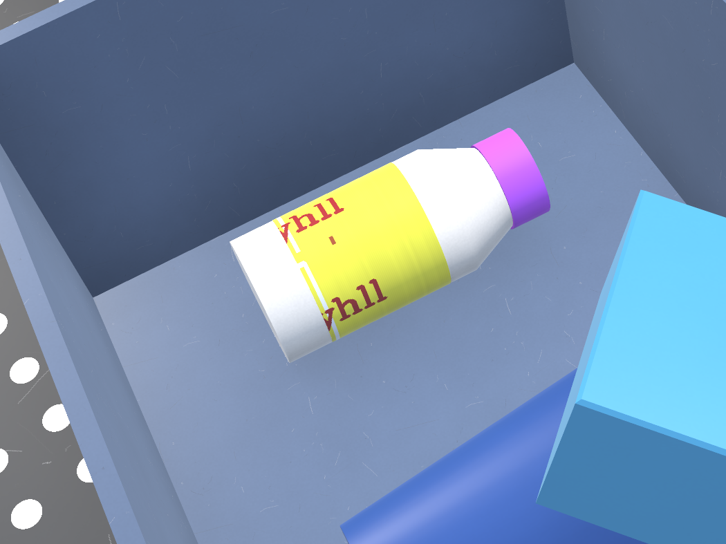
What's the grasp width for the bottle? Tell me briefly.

About 4.2 centimeters across.

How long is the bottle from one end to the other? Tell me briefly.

Roughly 9.7 centimeters at its longest.

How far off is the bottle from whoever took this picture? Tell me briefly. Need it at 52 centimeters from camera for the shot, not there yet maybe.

Around 49.1 centimeters.

